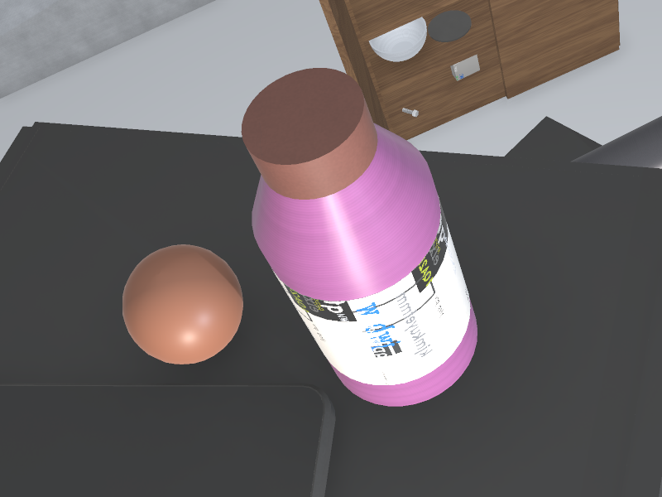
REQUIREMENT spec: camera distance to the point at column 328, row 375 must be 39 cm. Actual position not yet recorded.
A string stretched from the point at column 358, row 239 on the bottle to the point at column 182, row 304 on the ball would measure 9 cm.
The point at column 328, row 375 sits 29 cm from the camera.
